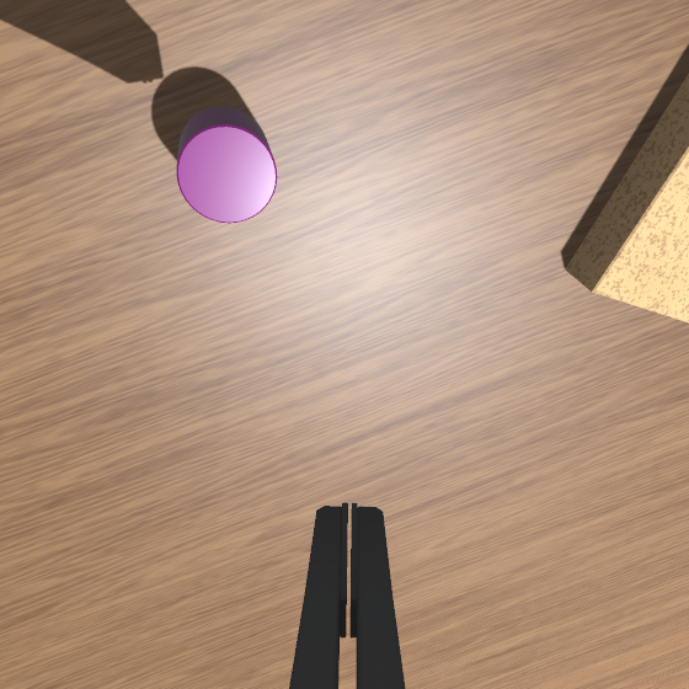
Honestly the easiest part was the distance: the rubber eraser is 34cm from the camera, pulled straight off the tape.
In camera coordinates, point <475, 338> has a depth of 27cm.
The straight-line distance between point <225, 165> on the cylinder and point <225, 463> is 16cm.
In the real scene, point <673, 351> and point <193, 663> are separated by 36cm, point to point.
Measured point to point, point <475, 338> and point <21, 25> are 21cm apart.
